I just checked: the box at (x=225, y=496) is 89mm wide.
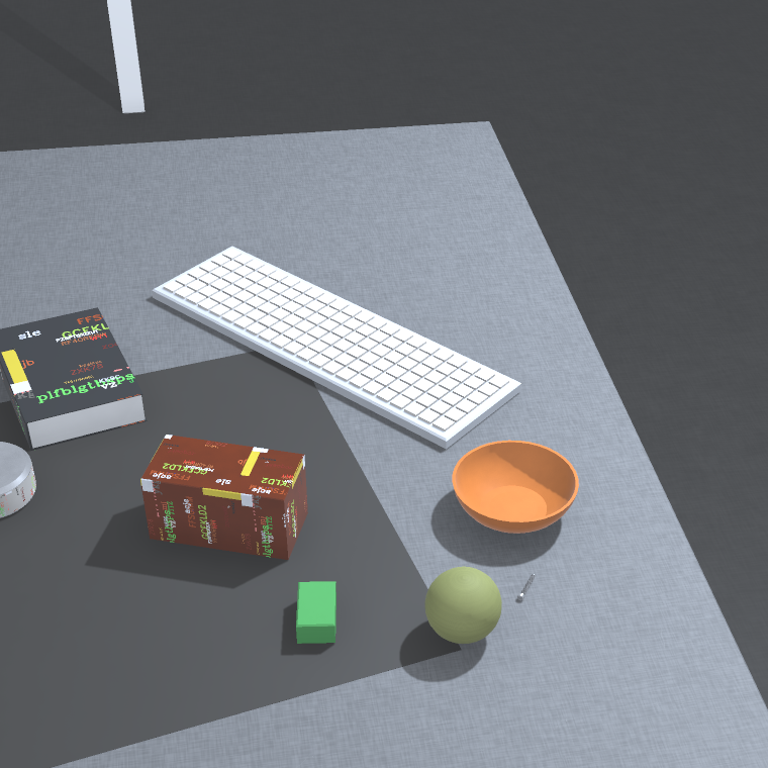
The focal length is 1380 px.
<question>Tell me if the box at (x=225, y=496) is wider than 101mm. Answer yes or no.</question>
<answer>no</answer>
